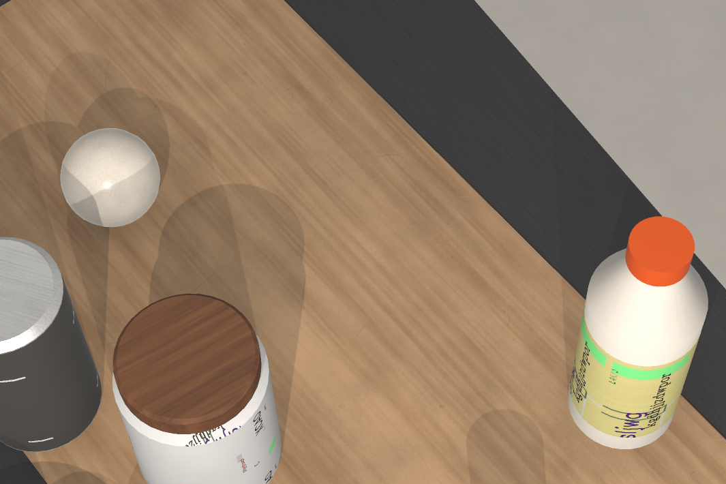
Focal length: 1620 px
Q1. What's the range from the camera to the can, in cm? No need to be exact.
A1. 77 cm.

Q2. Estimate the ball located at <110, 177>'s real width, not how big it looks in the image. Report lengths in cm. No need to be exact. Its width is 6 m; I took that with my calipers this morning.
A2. About 6 cm, going by the photo. Is 6 m a typo?

